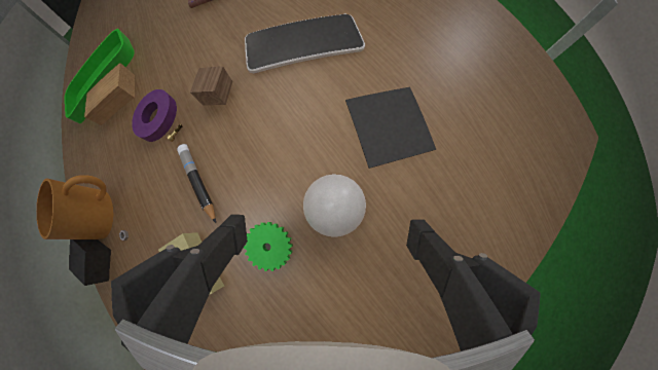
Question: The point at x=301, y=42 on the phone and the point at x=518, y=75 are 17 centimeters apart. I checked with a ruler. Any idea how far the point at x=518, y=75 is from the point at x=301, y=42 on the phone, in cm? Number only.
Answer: 17

